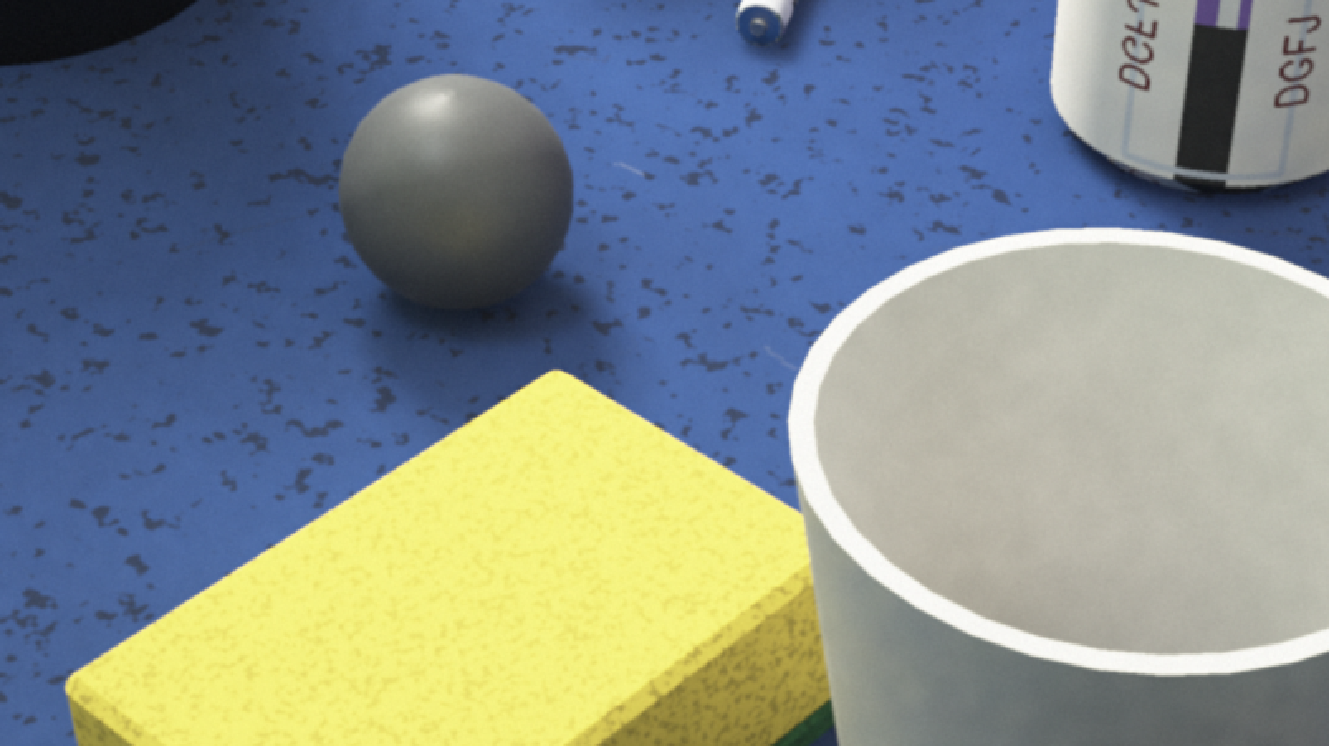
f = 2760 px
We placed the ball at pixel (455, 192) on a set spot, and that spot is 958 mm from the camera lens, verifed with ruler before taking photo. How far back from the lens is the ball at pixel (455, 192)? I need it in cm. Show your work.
Depth = 95.8 cm (as stated)
Answer: 95.8 cm
